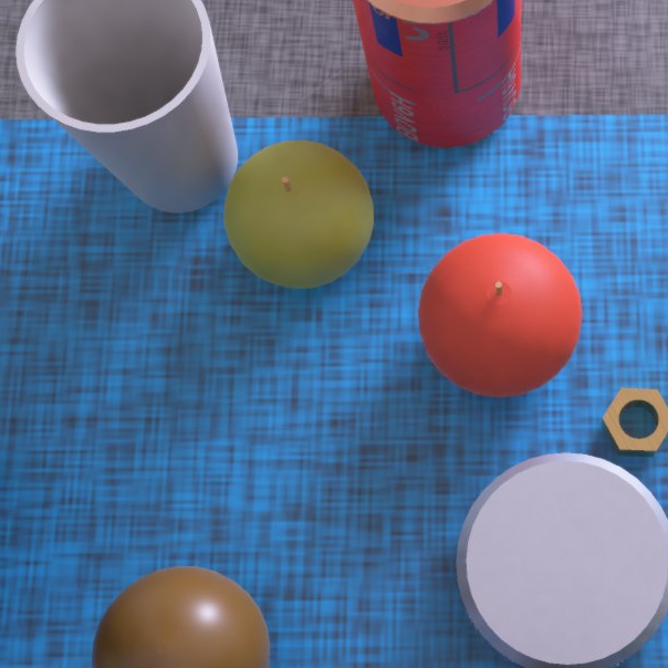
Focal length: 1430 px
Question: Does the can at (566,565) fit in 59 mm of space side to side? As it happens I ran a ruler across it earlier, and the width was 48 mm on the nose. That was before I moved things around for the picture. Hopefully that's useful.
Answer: Yes

